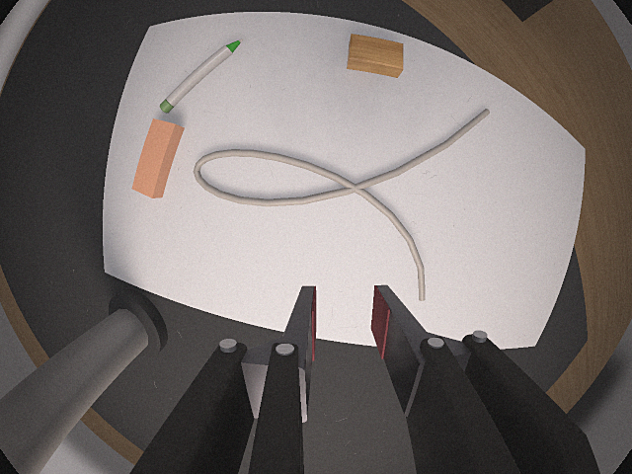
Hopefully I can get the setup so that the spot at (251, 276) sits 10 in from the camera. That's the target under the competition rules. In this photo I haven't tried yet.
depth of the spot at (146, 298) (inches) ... 9
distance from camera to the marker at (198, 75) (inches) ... 7
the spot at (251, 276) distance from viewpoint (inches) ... 8
